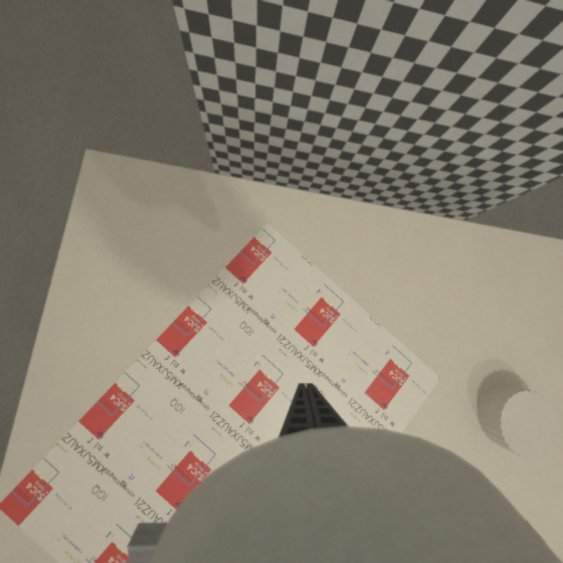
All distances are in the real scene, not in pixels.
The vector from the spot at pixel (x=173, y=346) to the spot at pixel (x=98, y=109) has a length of 52.5in.
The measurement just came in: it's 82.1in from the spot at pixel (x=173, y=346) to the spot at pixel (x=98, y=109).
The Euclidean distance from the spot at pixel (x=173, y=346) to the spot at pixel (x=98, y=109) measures 82.1in.
